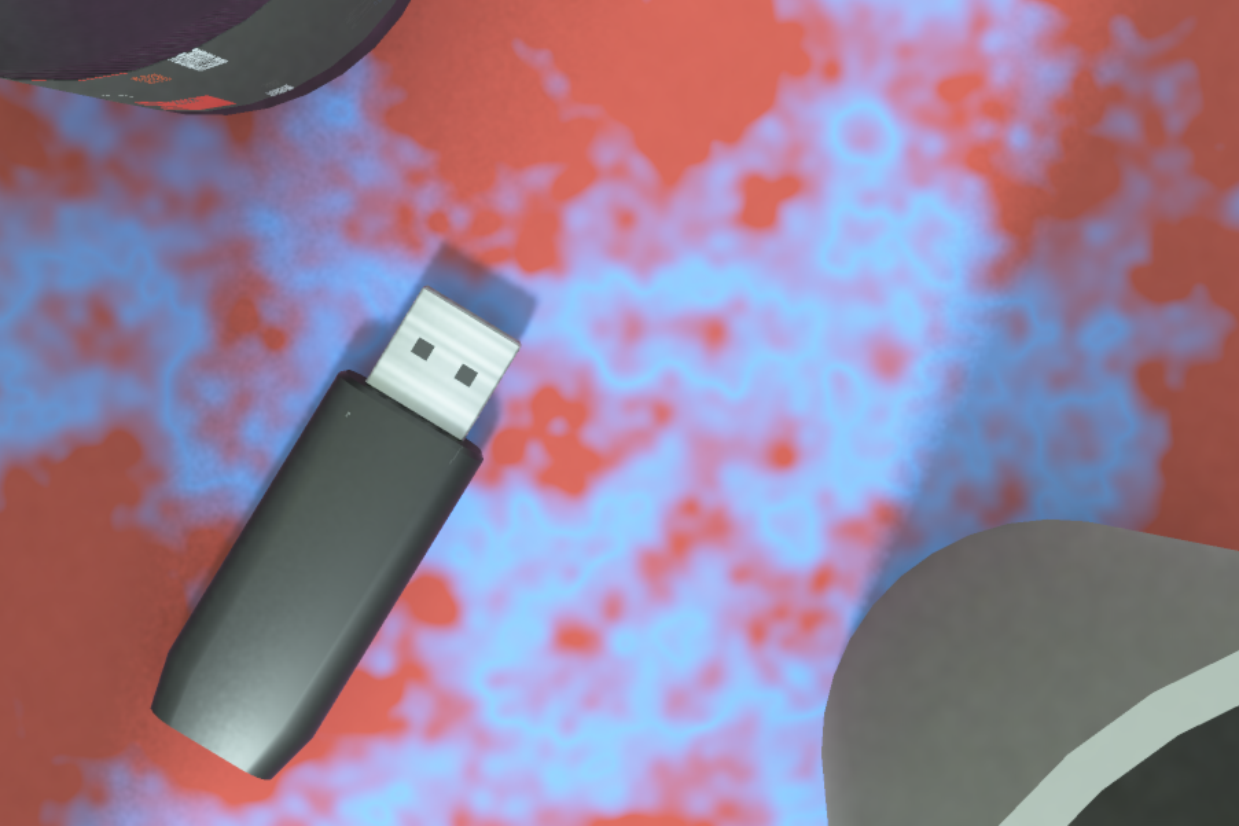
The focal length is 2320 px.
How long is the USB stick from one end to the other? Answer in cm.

5.3 cm

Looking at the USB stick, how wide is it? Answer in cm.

1.7 cm

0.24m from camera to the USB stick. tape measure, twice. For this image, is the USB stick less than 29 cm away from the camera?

yes

